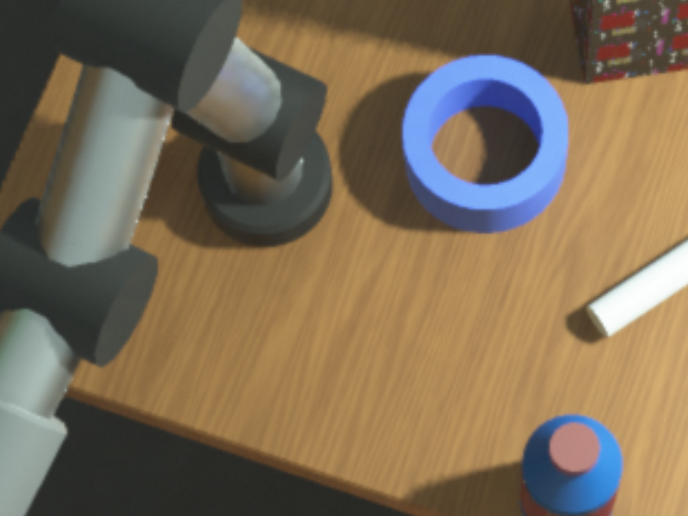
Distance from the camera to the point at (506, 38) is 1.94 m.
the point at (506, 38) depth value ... 1.94 m
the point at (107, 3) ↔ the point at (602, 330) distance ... 0.57 m
